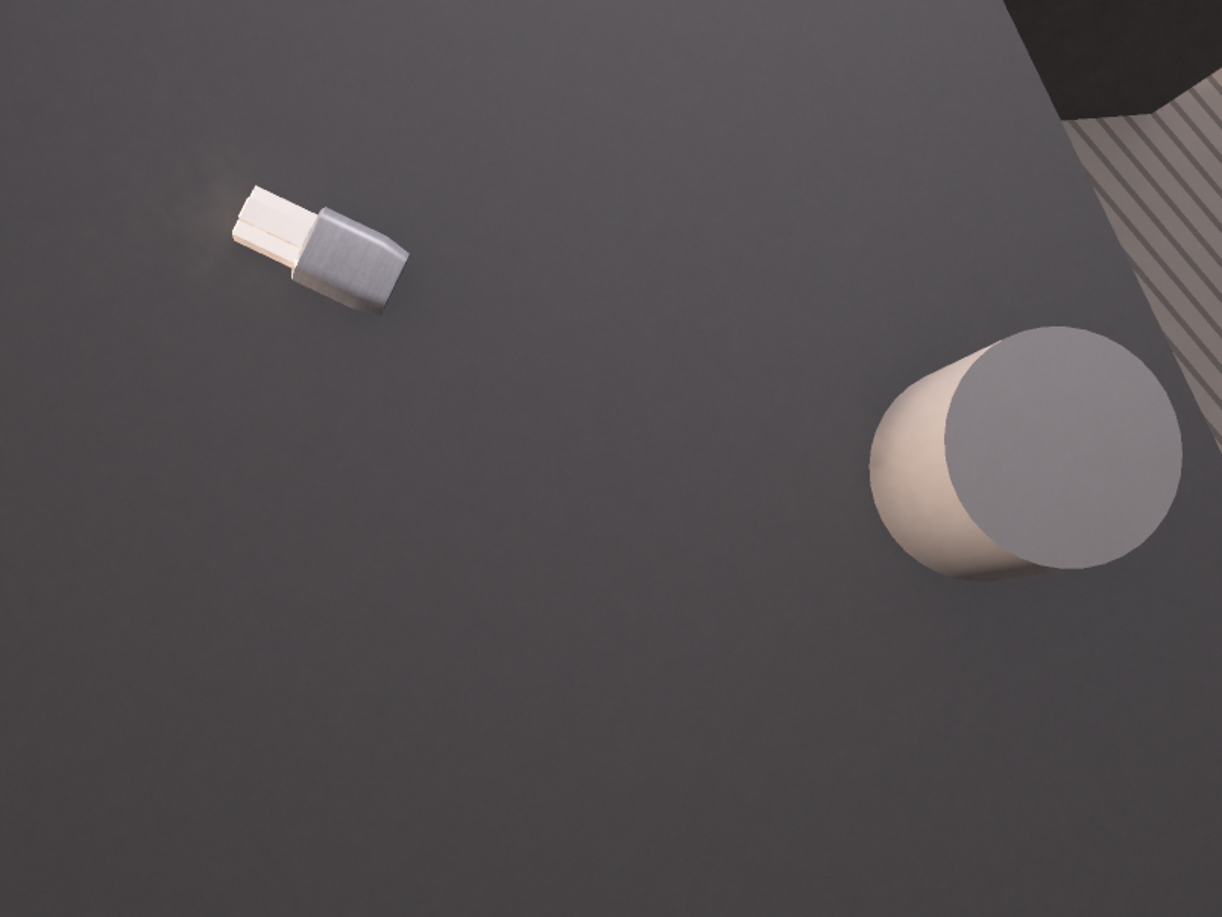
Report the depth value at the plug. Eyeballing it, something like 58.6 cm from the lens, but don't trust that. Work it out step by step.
Real size ≈ 3.6 cm
Edges: (241, 211), (394, 284)
Apparent size = √((394 − 241)² + (284 − 211)²) = 170 px
Focal length ≈ 2040 px
Depth = focal length × real size / apparent size = 2040 × 3.6 / 170 = 43.2 cm
